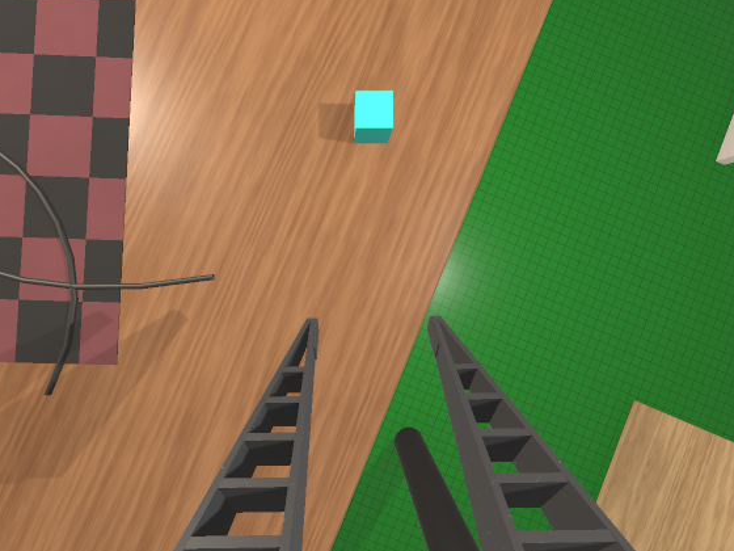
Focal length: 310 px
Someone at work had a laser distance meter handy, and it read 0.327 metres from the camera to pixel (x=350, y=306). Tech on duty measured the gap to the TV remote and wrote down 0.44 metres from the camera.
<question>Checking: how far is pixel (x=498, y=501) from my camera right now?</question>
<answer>0.094 metres</answer>
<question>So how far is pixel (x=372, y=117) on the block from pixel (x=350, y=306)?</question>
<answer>0.187 metres</answer>
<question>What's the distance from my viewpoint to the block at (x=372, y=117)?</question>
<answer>0.293 metres</answer>
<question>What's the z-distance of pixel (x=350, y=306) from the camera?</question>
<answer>0.327 metres</answer>
